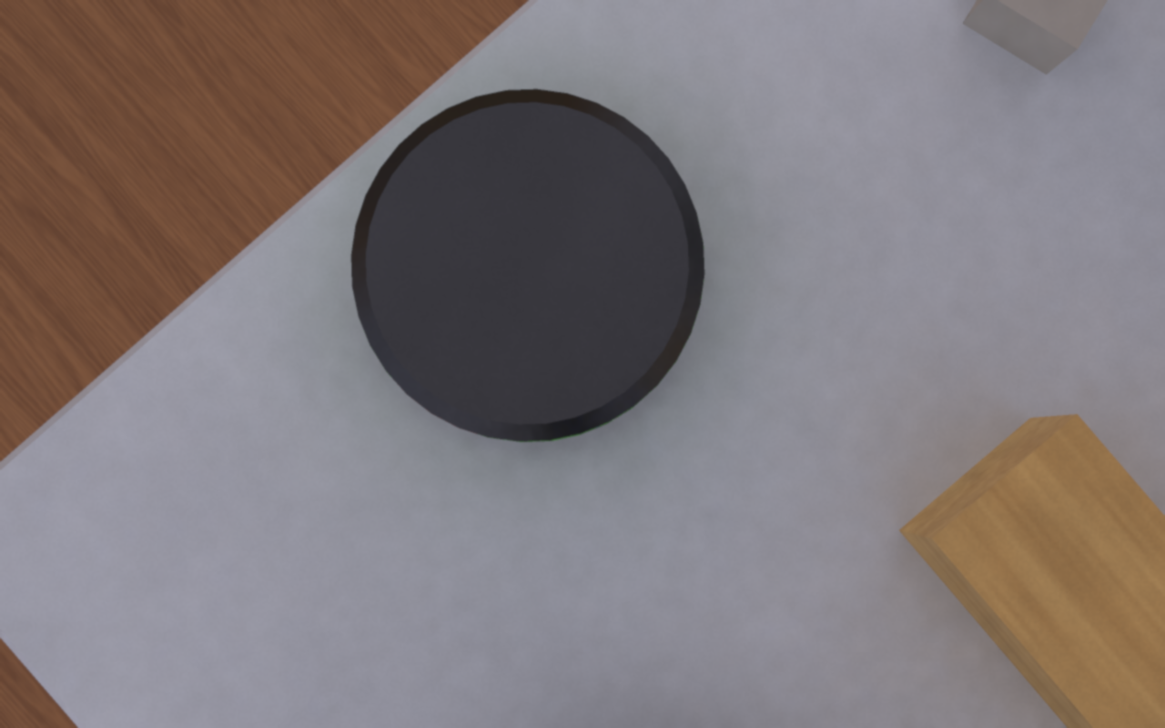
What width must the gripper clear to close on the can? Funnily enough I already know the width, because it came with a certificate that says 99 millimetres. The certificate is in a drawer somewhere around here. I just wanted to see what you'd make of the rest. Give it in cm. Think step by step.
True size ≈ 9.9 cm, as given
Answer: 9.9 cm
